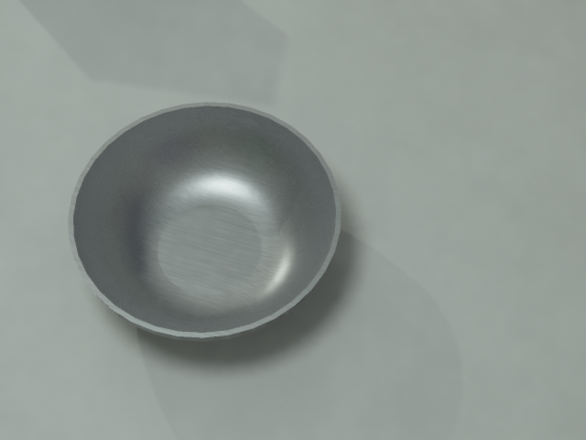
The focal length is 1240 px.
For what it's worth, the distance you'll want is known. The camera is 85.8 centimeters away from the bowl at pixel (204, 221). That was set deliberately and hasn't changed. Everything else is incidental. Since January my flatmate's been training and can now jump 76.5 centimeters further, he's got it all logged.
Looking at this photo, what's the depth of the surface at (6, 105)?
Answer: 91.4 centimeters
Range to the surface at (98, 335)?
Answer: 82 centimeters
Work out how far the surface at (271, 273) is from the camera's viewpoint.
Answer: 83.6 centimeters
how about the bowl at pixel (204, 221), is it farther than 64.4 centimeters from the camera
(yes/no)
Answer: yes
